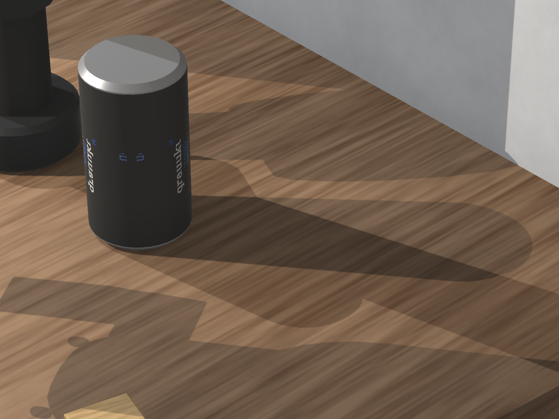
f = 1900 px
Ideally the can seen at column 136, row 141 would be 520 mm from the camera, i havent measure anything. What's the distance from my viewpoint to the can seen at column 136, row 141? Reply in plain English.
The can seen at column 136, row 141 is at a depth of 1139 mm.
